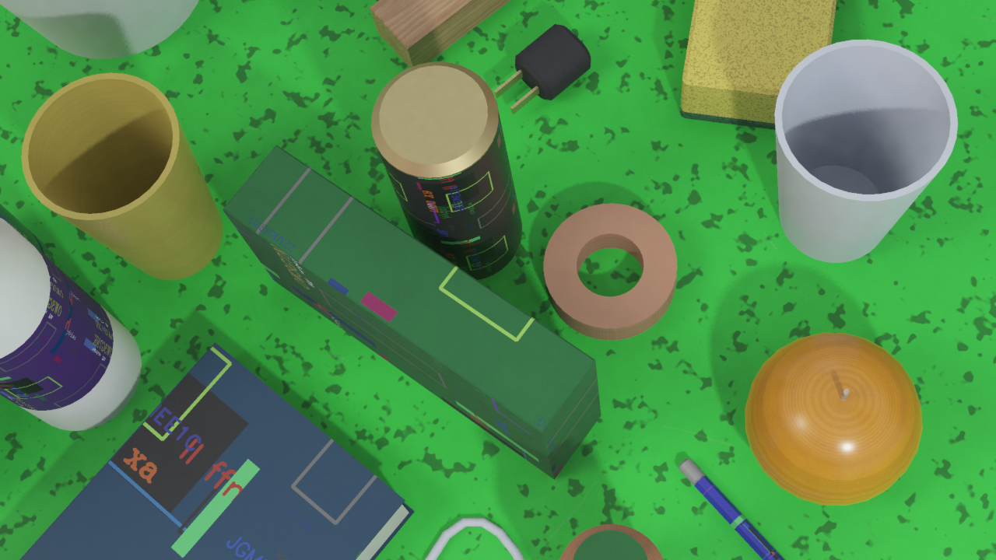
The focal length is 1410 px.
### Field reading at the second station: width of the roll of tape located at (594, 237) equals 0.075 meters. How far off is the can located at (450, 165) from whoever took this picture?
About 0.682 meters

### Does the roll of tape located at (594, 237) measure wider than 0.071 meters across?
Yes

